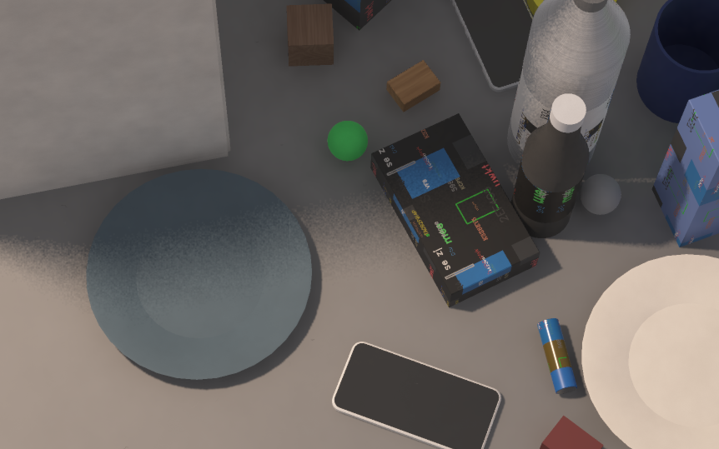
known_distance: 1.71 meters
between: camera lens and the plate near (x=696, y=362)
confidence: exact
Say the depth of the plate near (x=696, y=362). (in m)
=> 1.71 metres
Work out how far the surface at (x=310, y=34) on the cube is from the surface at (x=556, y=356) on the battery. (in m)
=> 0.38 metres
